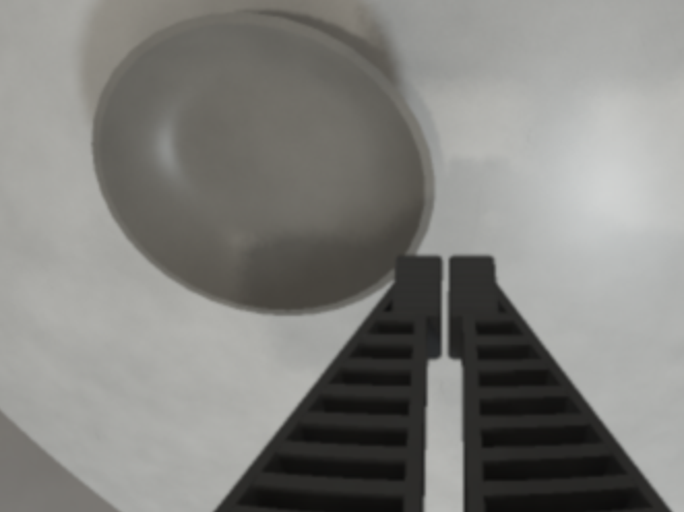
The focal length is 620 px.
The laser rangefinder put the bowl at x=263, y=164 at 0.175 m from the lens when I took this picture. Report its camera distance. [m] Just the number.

0.175

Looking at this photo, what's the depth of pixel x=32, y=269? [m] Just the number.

0.225

